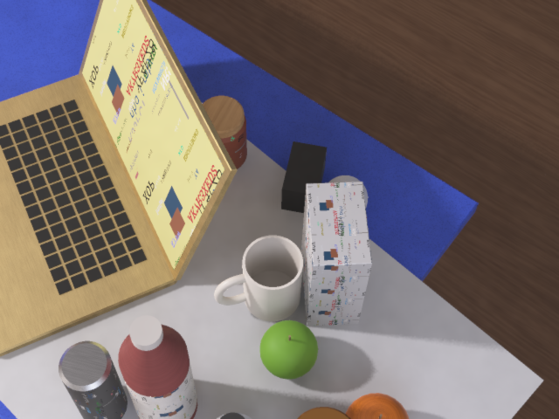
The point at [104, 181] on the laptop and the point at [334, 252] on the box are 36.1 cm apart.
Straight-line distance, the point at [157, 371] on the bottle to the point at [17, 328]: 27 cm.
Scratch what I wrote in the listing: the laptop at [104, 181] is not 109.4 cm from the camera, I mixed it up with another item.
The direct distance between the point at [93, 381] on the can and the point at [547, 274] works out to 137.2 cm.
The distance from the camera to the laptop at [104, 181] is 117.7 cm.
